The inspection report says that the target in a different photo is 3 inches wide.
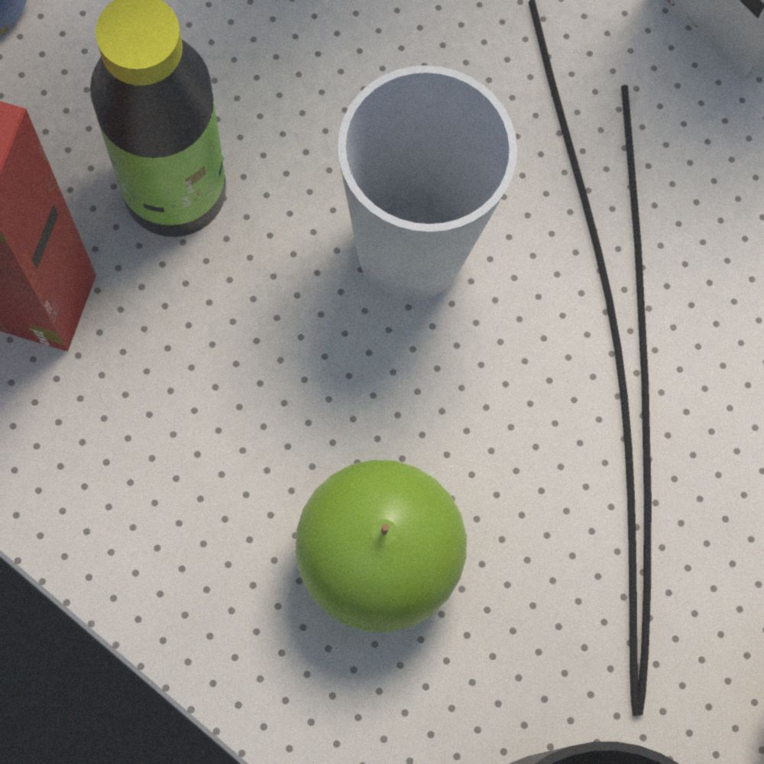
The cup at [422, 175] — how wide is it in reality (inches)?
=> 2.6 inches.
